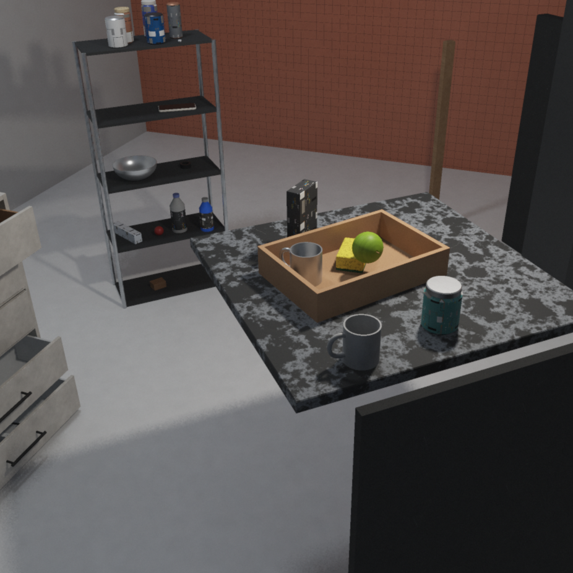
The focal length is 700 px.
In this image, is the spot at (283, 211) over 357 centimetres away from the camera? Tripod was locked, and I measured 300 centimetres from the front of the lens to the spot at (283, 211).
No.
